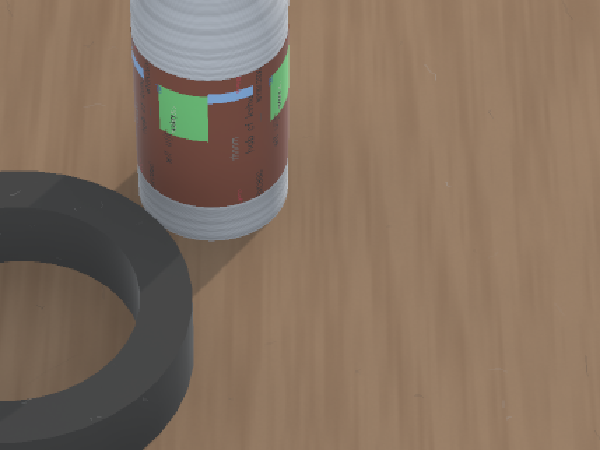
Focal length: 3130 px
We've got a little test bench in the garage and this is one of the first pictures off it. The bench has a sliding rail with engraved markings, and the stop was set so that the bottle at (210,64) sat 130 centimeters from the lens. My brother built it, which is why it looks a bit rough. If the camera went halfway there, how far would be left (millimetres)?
650 millimeters
